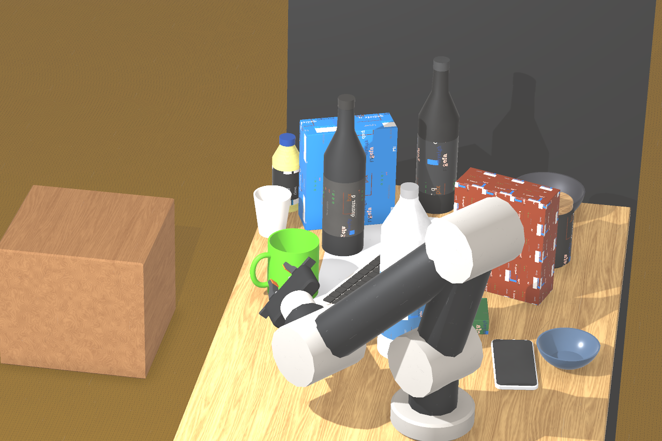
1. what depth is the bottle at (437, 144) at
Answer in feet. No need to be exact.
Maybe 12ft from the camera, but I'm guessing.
15ft.
